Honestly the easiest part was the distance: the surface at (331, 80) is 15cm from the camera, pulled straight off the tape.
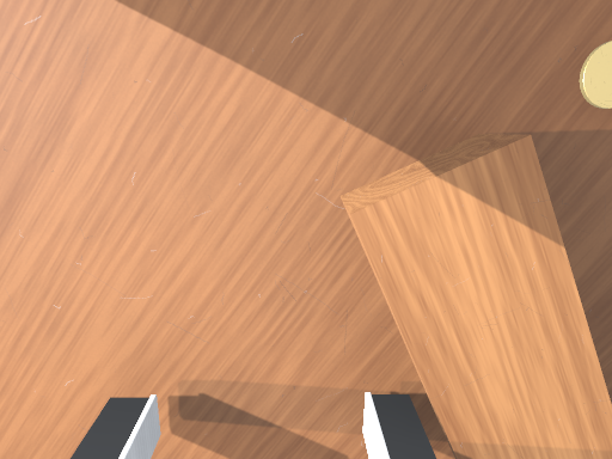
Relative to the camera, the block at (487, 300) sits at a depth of 13.4cm.
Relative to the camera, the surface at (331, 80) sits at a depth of 15cm.
